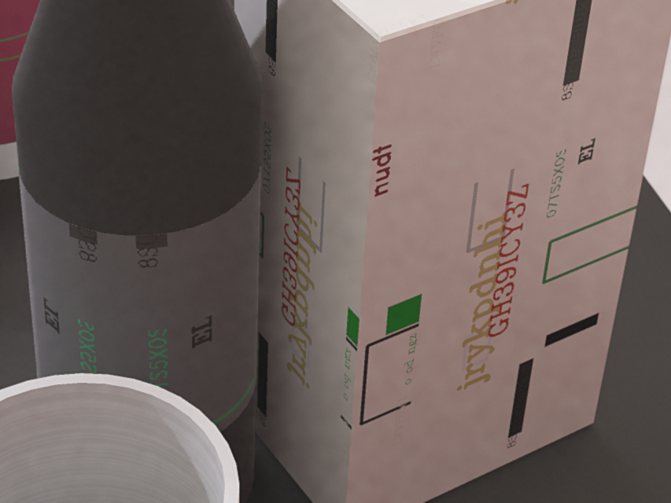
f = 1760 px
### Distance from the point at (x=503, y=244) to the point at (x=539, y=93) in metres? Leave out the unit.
0.05

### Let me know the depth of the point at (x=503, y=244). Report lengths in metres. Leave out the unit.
0.46

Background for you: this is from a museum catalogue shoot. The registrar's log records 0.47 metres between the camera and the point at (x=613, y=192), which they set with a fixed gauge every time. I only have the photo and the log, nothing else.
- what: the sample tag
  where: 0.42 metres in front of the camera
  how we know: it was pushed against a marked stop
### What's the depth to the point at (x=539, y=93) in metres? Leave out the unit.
0.43

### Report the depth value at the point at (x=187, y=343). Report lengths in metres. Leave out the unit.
0.44

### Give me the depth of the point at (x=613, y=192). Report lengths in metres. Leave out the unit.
0.47

